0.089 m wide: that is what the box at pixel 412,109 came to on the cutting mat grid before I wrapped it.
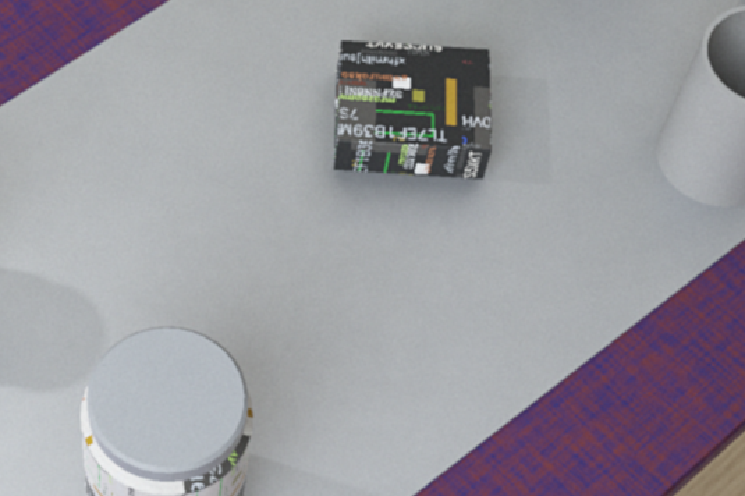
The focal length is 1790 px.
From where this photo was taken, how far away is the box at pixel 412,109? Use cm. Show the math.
True size ≈ 8.9 cm (from the question)
Edge pixels: (335, 104), (491, 114)
Size in the image = sqrt((491 - 335)^2 + (114 - 104)^2) = 156 px
Distance = focal length * true size / size in the image = 1790 * 8.9 / 156 = 102.1 cm
